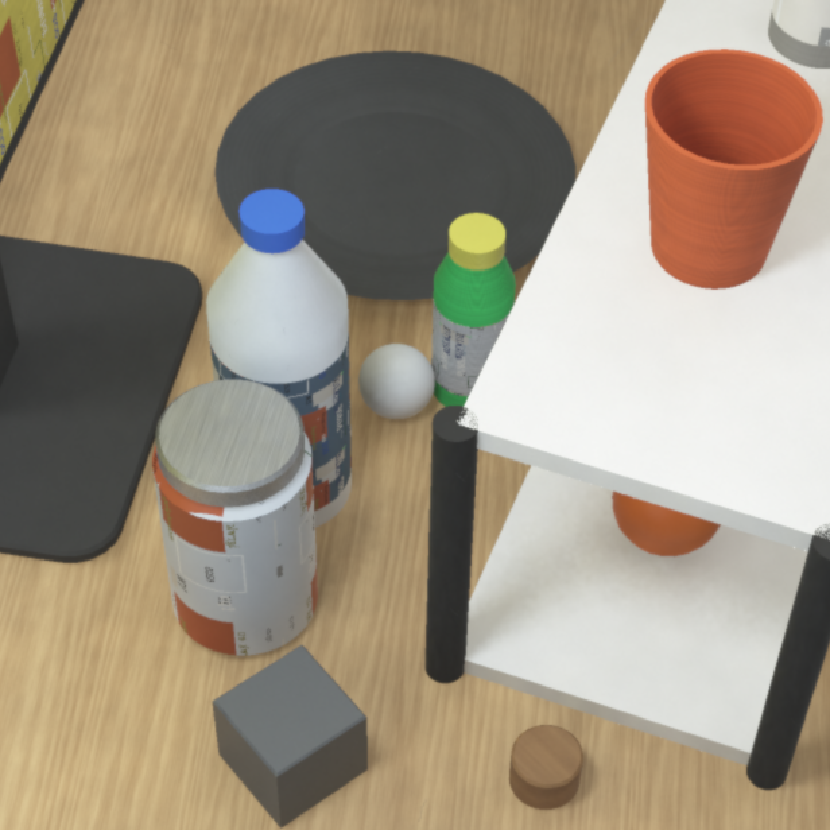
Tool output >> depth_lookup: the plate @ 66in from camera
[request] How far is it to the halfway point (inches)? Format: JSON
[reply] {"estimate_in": 33}
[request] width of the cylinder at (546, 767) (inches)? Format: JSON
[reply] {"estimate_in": 1.8}
